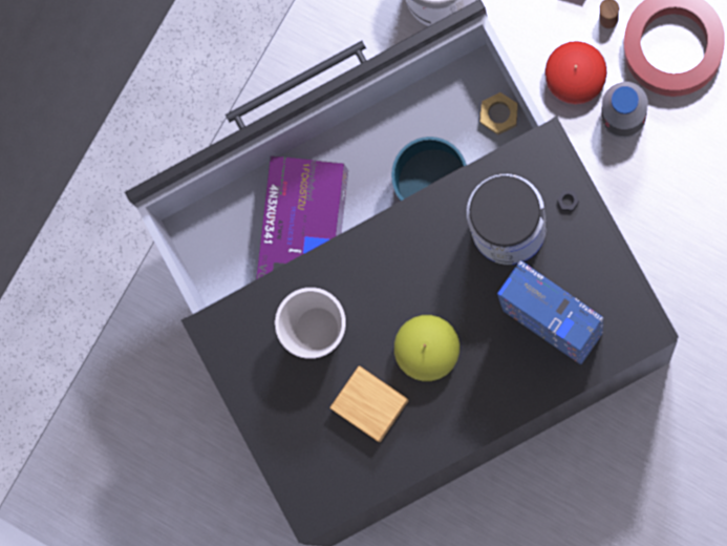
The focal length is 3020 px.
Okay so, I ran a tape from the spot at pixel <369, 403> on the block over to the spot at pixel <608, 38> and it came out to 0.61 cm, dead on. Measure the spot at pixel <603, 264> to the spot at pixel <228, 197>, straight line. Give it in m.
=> About 0.45 m
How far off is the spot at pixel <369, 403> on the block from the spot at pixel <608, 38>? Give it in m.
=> About 0.61 m, going by the photo. Is 0.61 cm a typo?
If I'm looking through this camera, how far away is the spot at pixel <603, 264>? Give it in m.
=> About 3.11 m
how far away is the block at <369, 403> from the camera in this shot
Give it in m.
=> About 3.09 m
